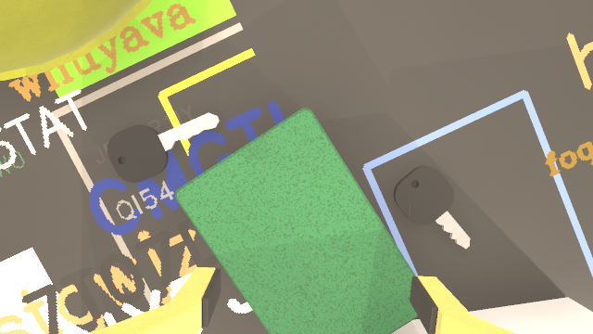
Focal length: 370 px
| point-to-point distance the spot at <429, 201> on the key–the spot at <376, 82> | 6.5 centimetres. |
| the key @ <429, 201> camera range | 18.6 centimetres. |
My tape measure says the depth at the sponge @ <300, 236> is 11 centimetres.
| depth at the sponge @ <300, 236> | 11 centimetres. |
